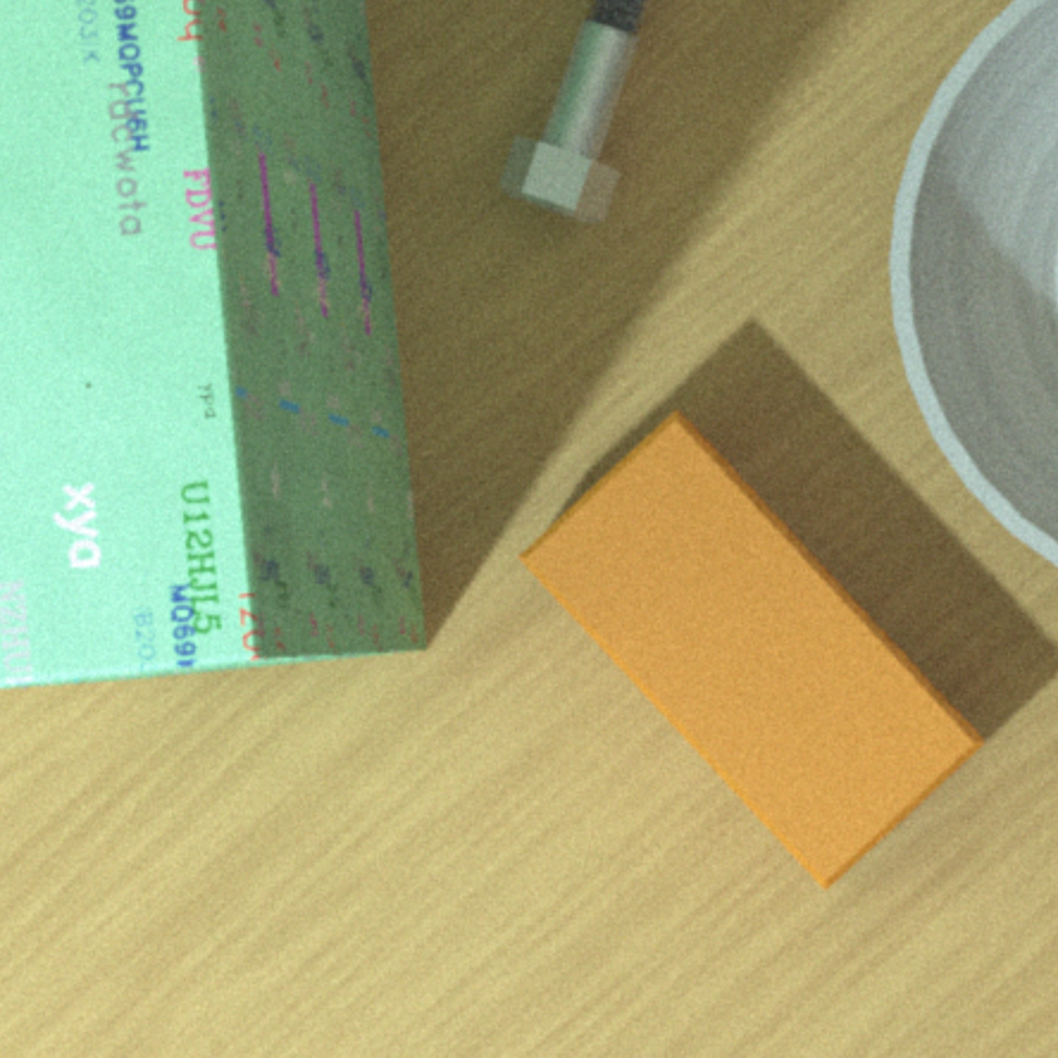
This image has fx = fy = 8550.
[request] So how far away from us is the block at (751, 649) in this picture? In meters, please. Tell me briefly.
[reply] Maybe 1.37 meters.
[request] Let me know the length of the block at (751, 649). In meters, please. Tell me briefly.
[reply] Estimated 0.07 meters.
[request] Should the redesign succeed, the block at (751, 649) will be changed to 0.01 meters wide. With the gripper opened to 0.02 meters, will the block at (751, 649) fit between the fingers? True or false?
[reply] false
